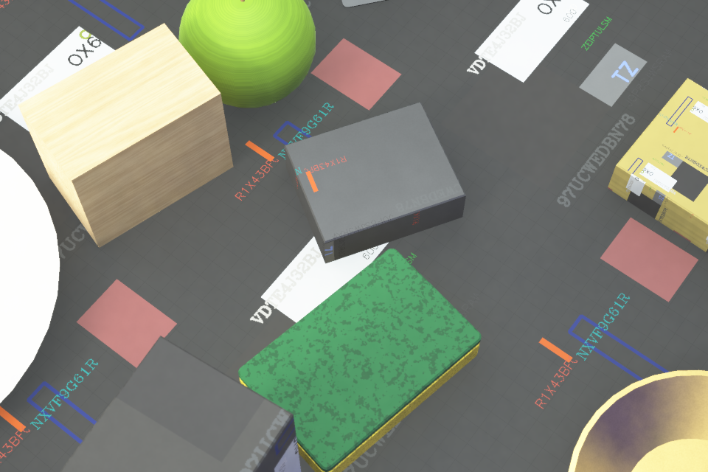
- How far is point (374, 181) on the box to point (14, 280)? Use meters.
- 0.212 m
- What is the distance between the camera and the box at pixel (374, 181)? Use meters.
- 0.707 m
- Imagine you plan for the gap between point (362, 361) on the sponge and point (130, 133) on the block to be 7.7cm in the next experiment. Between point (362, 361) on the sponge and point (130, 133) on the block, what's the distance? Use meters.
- 0.175 m
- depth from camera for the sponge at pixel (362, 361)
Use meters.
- 0.659 m
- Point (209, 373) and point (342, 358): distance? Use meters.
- 0.163 m
